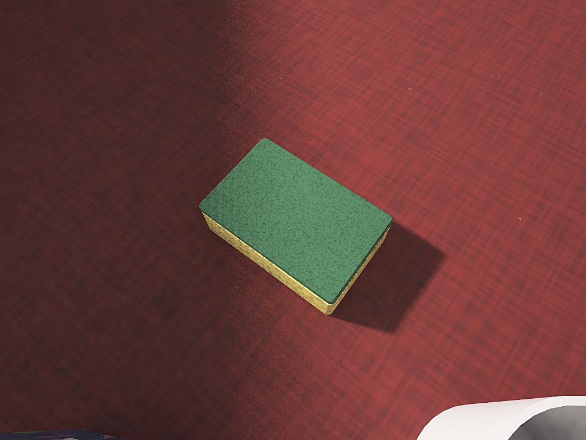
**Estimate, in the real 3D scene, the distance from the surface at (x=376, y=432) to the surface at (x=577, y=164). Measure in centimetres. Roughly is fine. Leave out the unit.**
23

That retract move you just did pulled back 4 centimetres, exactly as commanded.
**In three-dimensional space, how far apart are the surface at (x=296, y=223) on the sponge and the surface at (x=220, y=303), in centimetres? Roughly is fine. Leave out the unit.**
7

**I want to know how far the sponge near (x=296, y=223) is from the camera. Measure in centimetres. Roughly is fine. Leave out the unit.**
24

